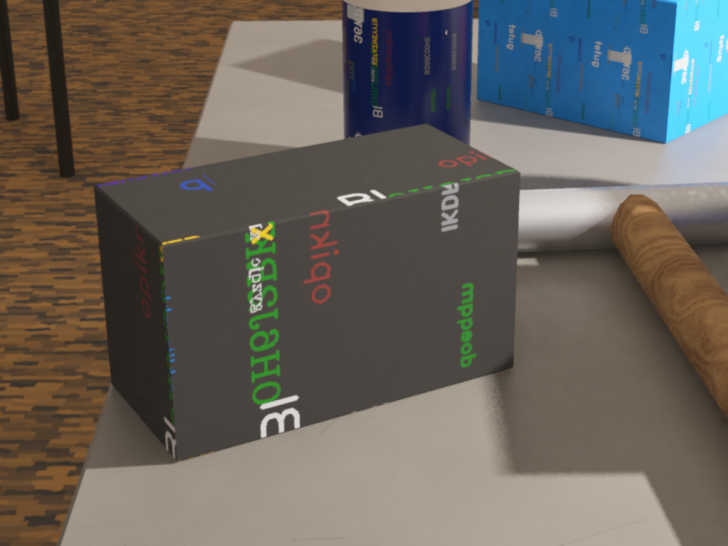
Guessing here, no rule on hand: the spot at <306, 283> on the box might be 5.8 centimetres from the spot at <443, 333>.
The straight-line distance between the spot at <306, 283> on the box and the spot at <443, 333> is 6.1 centimetres.
